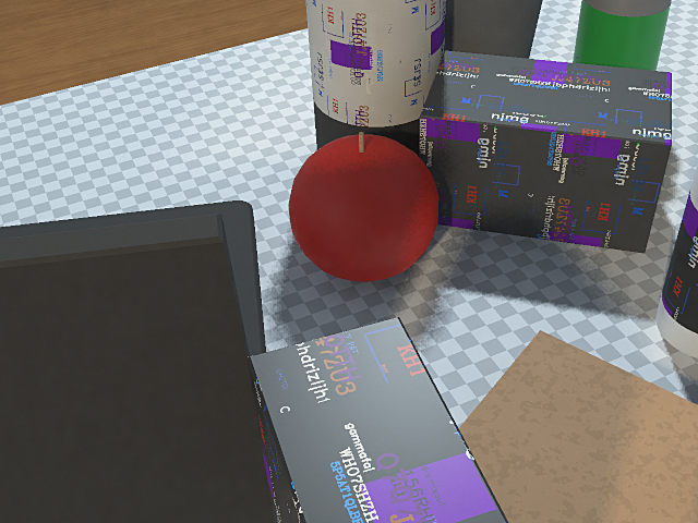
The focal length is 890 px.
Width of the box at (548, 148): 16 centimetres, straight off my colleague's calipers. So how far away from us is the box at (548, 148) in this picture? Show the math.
Physical size: about 16.0 cm, as given
Endpoints: (419, 139), (666, 163)
Apparent size = sqrt((666 - 419)^2 + (163 - 139)^2) = 248 px
Distance = focal length * physical size / apparent size = 890 * 16.0 / 248 = 57.4 cm
